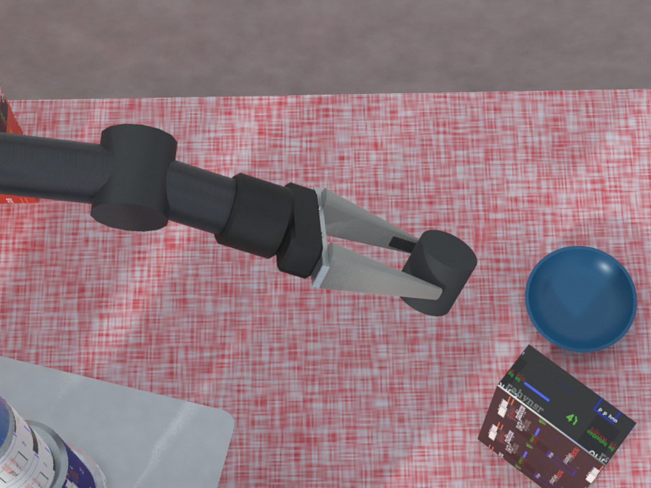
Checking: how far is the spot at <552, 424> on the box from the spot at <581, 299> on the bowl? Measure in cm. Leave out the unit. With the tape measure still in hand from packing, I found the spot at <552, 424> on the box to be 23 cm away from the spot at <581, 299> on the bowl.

23

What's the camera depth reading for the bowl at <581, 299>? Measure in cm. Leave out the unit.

118.4

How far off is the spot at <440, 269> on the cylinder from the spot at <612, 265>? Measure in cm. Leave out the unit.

19.4

